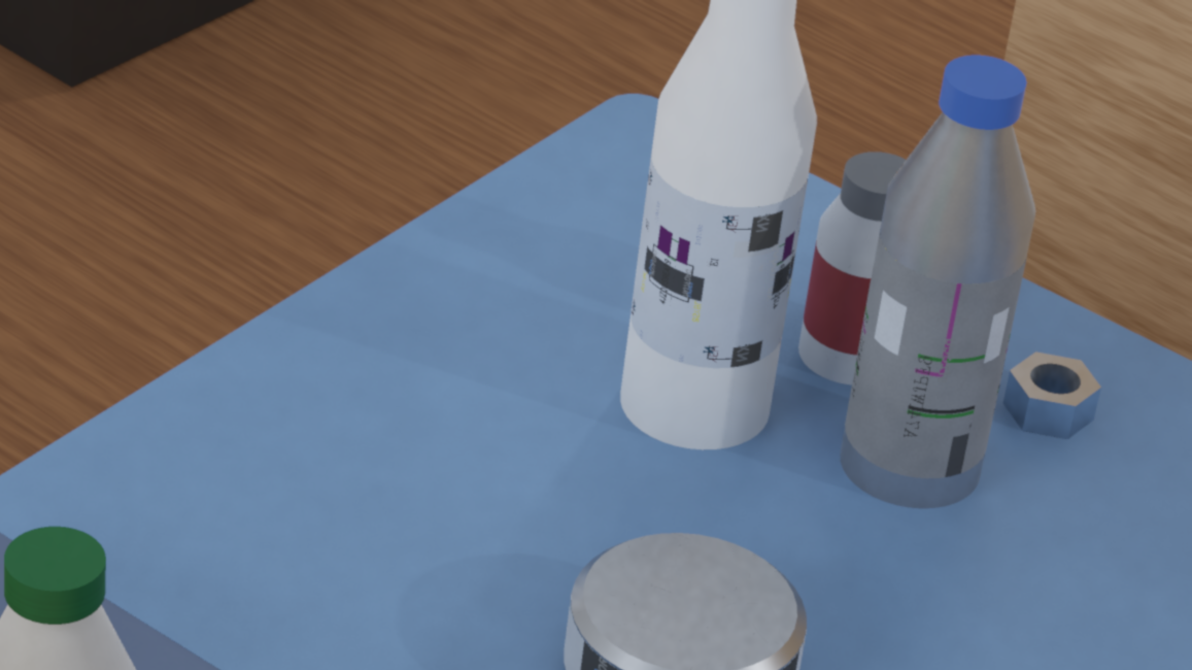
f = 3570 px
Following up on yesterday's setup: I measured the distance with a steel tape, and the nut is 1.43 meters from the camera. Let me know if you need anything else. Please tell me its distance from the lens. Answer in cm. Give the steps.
Distance: about 143.0 cm (as stated)
There's nothing to calculate: the depth is 143.0 cm.
